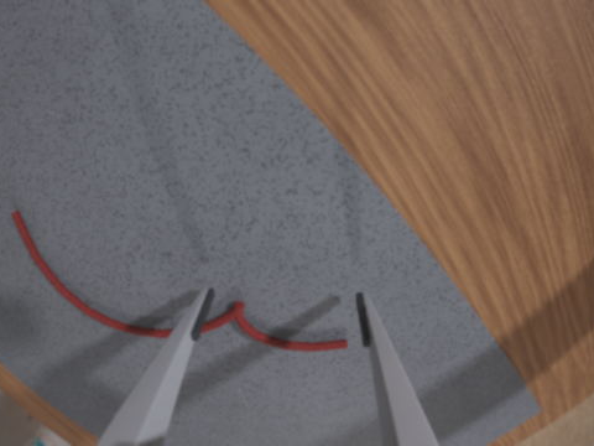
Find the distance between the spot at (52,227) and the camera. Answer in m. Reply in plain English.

The depth is 0.146 m.

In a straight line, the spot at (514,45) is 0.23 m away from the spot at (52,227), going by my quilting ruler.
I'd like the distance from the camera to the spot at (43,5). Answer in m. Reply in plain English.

The camera is 0.102 m from the spot at (43,5).

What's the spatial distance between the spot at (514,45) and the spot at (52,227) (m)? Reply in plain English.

I get 0.23 m.

